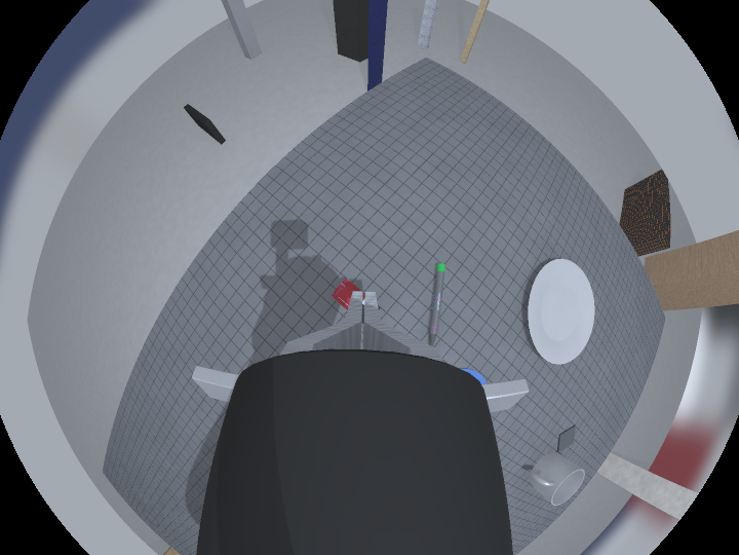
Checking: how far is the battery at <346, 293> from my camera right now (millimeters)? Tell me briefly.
Roughly 319 mm from the viewpoint.
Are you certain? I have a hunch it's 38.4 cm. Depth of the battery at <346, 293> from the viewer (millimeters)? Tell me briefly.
Depth: 319 mm.
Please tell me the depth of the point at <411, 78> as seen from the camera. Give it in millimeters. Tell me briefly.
It's about 415 mm away.
